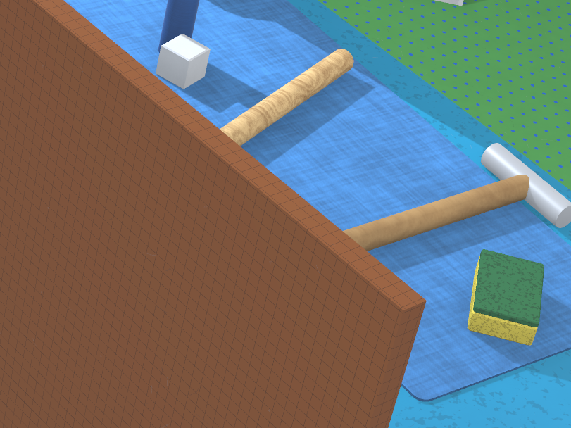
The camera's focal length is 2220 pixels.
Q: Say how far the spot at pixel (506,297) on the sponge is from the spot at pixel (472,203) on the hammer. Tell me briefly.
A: Just about 0.15 meters.
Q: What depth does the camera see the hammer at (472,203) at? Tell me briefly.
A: That's 2.11 meters.
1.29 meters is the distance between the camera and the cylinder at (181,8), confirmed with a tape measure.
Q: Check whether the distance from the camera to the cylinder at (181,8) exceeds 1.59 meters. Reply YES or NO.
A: NO.
